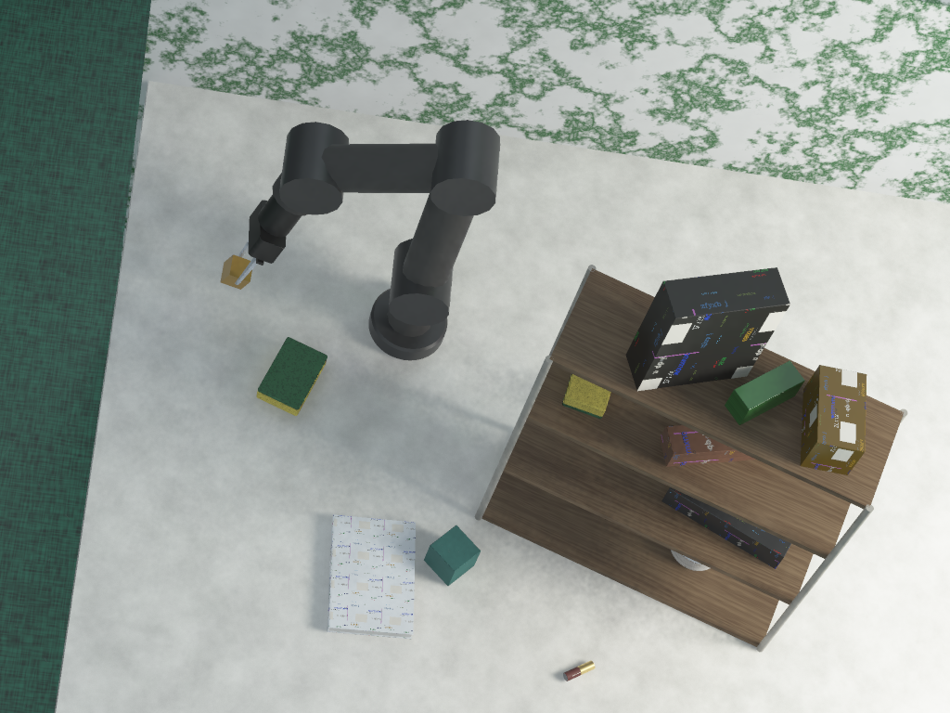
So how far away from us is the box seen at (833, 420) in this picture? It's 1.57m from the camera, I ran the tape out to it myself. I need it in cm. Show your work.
Distance from the camera = 157.0 cm (as stated)
There's nothing to calculate: the depth is 157.0 cm.
